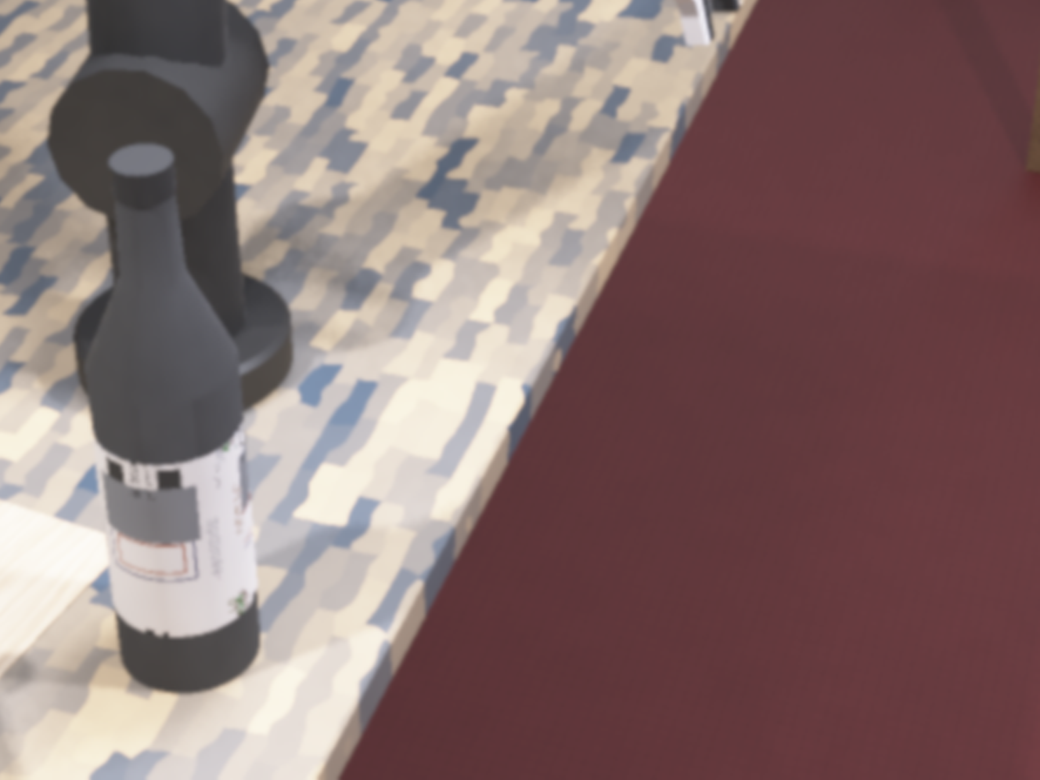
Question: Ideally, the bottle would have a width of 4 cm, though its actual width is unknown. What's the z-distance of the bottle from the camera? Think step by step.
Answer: Actual size ≈ 7.5 cm
Endpoints: (91, 424), (244, 412)
Size in pixels = sqrt((244 - 91)^2 + (424 - 412)^2) = 153 px
Focal length ≈ 2210 px
Depth = focal length * actual size / size in pixels = 2210 * 7.5 / 153 = 108.3 cm
